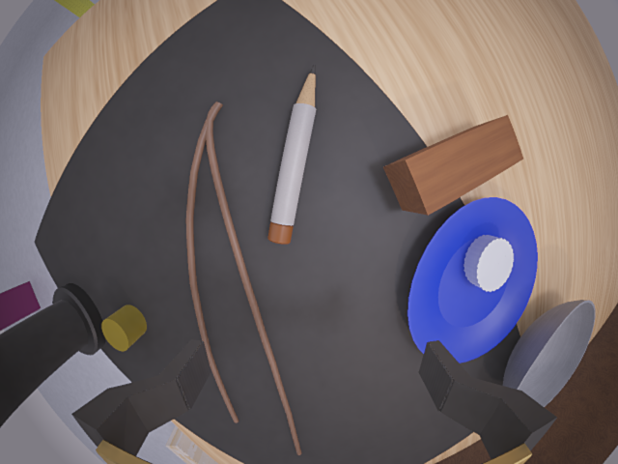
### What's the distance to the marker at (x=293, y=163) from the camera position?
It's roughly 16.2 cm from the lens.

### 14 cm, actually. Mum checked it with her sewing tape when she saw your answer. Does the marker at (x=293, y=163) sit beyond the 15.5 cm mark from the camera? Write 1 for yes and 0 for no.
0

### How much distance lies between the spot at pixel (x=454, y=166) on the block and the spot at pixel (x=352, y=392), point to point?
19.6 cm

